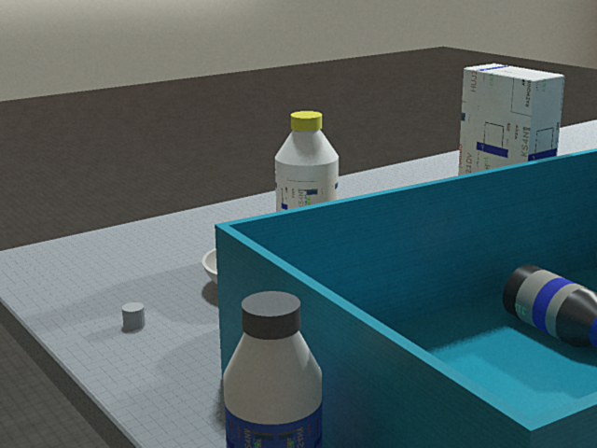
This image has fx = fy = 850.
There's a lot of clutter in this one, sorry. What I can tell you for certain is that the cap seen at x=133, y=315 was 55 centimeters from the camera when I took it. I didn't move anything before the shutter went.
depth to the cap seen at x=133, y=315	55 centimeters
